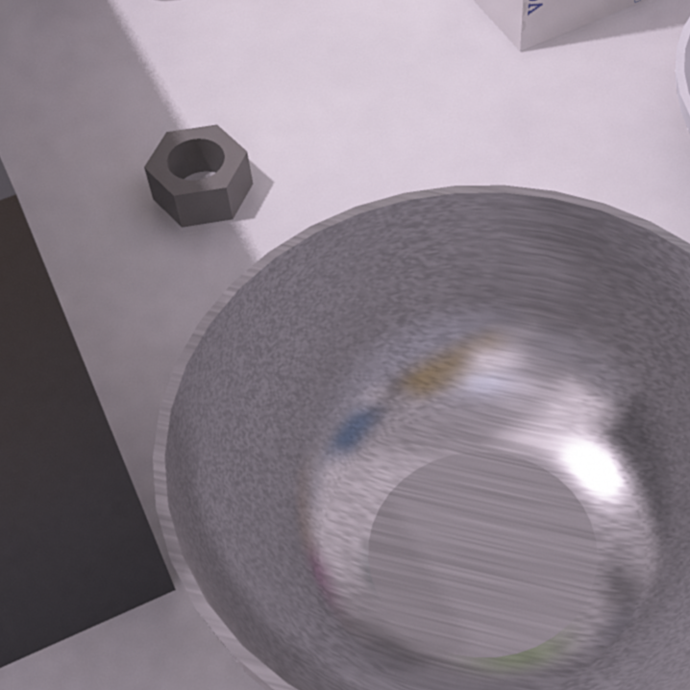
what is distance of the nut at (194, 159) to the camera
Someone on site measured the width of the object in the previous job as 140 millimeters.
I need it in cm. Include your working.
True span ≈ 3.6 cm
Edge pixels: (148, 183), (249, 167)
Span in pixels = √((249 − 148)² + (183 − 167)²) = 102 px
Focal length ≈ 1280 px
Distance = focal length × true span ÷ span in pixels = 1280 × 3.6 ÷ 102 = 45.2 cm
